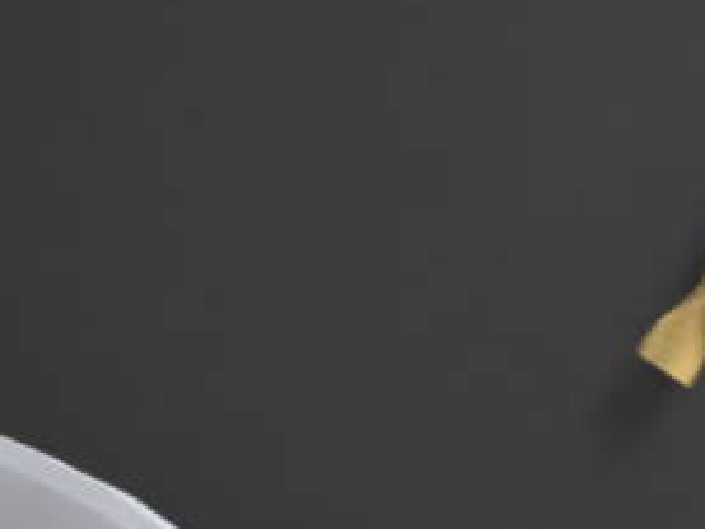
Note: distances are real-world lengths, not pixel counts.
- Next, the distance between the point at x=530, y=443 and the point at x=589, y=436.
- 0.011 metres
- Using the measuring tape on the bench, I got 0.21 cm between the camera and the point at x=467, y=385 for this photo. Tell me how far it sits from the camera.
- It looks closer to 0.21 metres, so I'd double-check that 0.21 cm.
